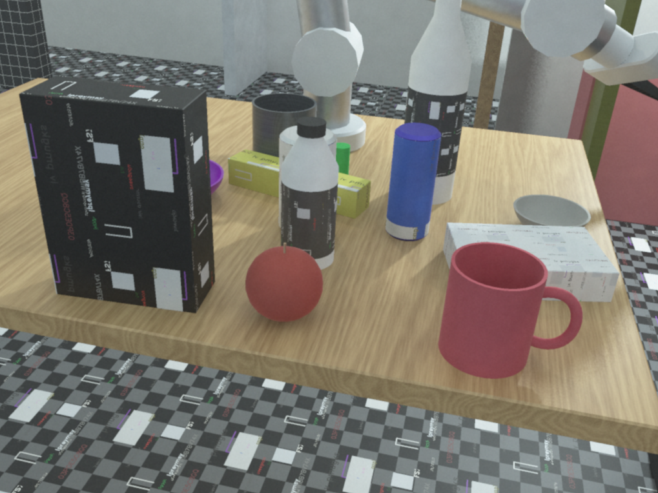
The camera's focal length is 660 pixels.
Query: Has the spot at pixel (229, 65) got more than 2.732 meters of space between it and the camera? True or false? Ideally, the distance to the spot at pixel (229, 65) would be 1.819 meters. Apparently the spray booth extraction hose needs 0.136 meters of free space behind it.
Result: True.
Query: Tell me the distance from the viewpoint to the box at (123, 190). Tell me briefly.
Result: Approximately 0.599 meters.
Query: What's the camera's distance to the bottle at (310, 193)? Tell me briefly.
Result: Estimated at 0.686 meters.
